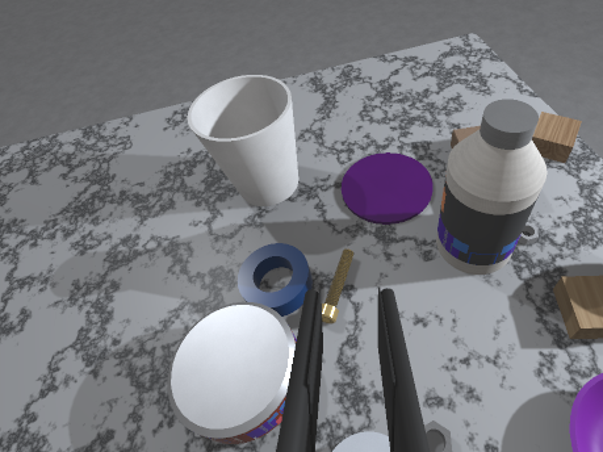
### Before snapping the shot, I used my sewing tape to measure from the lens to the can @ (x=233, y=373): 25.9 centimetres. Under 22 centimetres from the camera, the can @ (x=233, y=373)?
no

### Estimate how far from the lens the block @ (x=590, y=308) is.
That's 24.6 centimetres.

